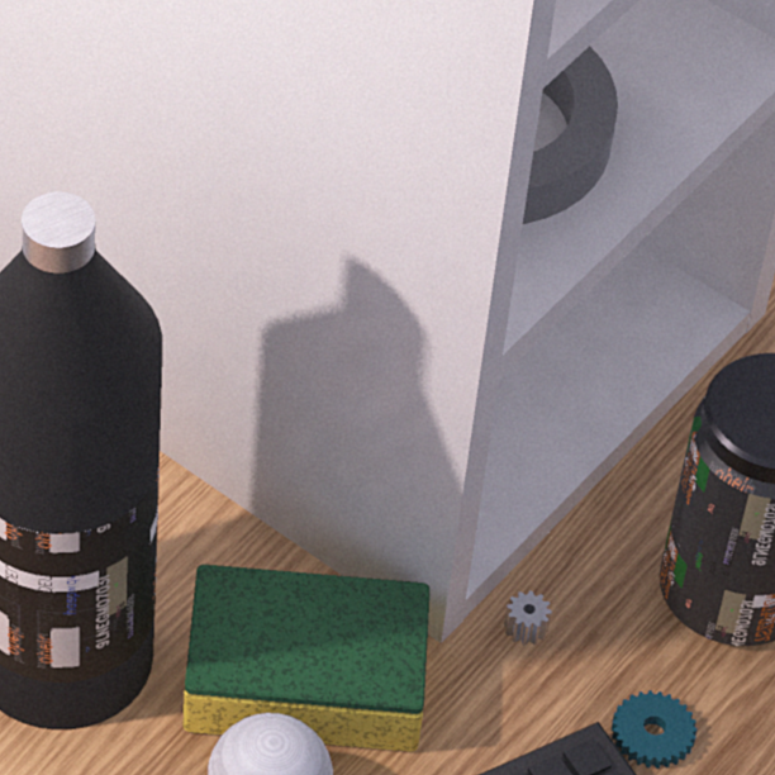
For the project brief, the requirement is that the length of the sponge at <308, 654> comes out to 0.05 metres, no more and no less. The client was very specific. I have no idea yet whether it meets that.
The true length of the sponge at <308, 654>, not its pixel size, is 0.11 metres.
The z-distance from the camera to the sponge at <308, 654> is 1.61 metres.
